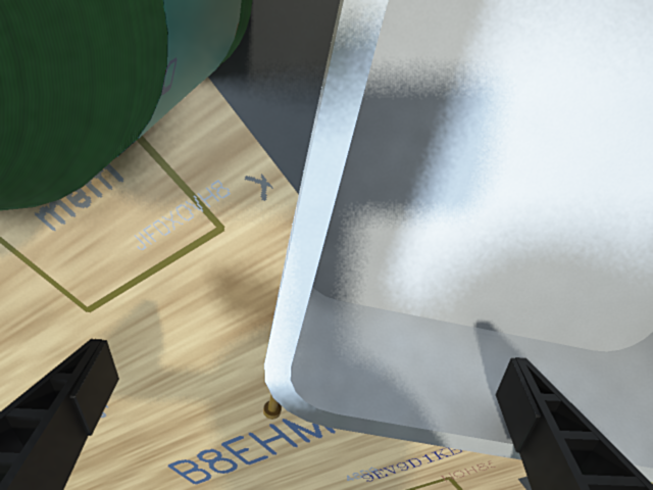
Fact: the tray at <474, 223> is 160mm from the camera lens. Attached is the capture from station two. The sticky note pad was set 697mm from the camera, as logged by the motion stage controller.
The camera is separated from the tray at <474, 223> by 160mm.
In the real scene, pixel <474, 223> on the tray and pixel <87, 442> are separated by 241mm, point to point.
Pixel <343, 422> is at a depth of 139mm.
